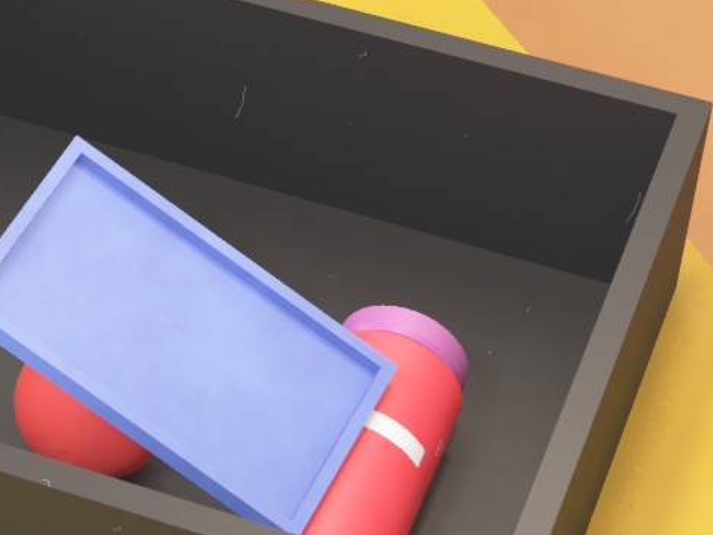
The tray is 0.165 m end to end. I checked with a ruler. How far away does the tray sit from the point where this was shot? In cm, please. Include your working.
Physical size ~ 16.5 cm (as stated)
Edge pixels: (12, 221), (343, 458)
Size in the image = sqrt((343 - 12)**2 + (458 - 221)**2) = 407 px
Focal length ~ 2560 px
Distance from the camera = focal length * physical size / size in the image = 2560 * 16.5 / 407 = 103.8 cm
